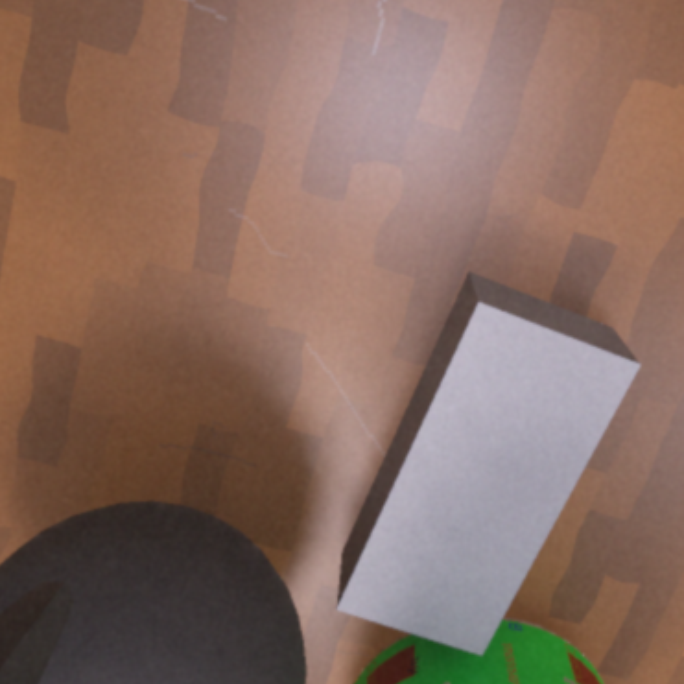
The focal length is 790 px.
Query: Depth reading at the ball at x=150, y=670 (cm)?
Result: 13.1
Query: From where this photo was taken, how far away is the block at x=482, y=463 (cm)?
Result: 15.4
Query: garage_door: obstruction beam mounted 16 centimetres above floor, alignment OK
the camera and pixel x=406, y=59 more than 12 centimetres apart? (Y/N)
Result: Y
